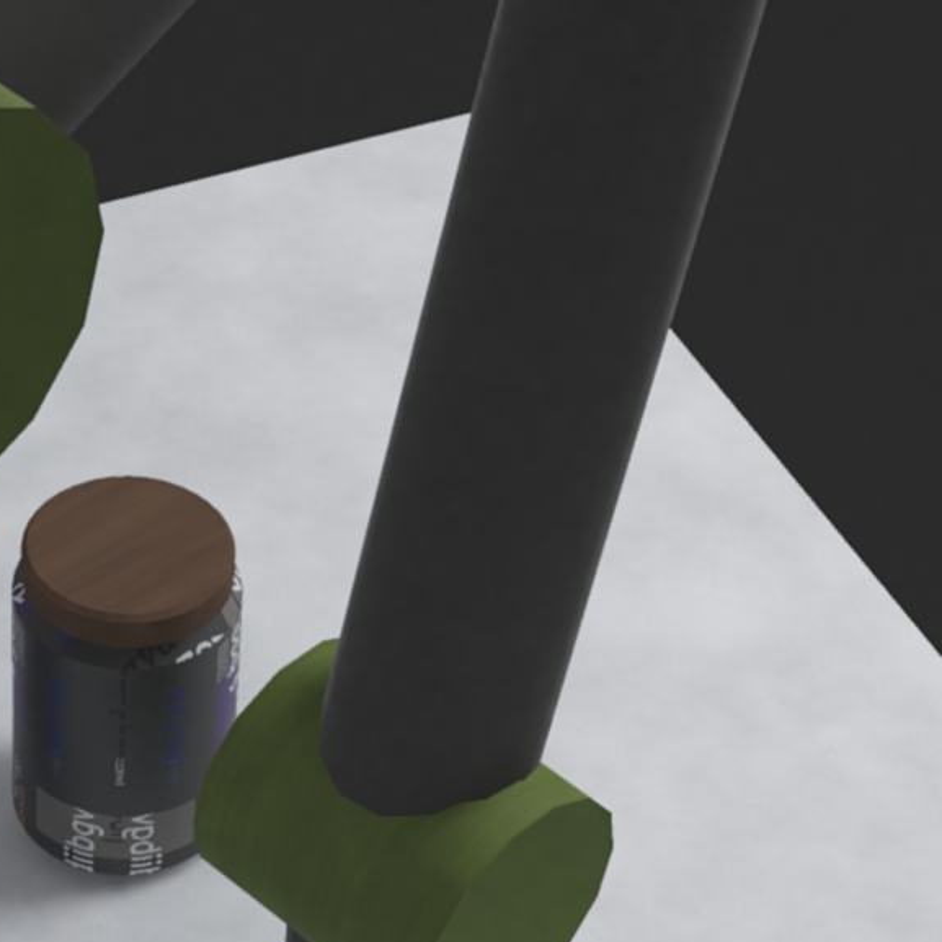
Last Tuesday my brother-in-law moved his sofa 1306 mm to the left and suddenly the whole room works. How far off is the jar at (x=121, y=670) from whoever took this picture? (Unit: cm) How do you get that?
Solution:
Actual span ≈ 7.4 cm
Edge pixels: (12, 675), (237, 675)
Span in pixels = 237 - 12 = 225 px
Focal length ≈ 3670 px
Distance from the camera = focal length · actual span / span in pixels = 3670 · 7.4 / 225 = 120.7 cm
